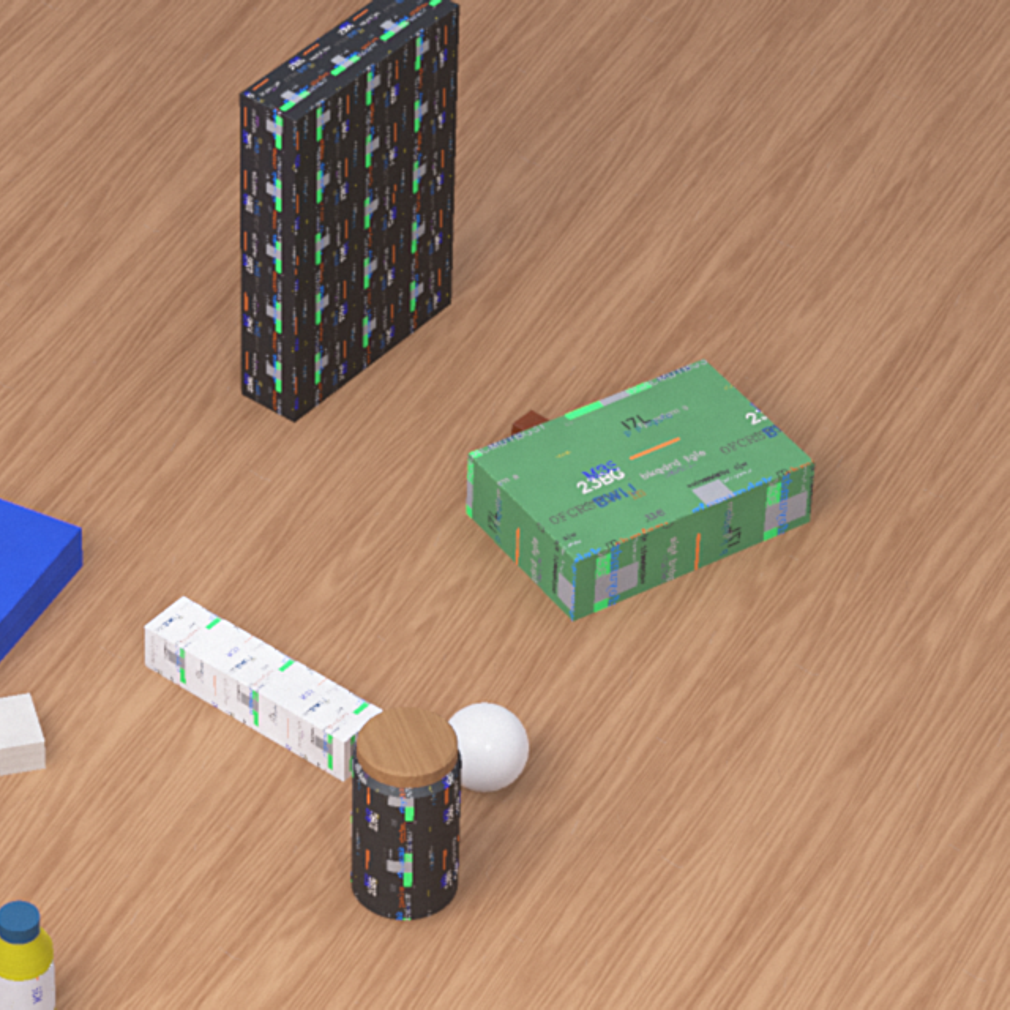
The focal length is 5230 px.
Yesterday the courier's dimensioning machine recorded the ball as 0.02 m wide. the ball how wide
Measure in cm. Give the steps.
Actual span = 2.0 cm (from the question)
So the width is 2.0 cm.
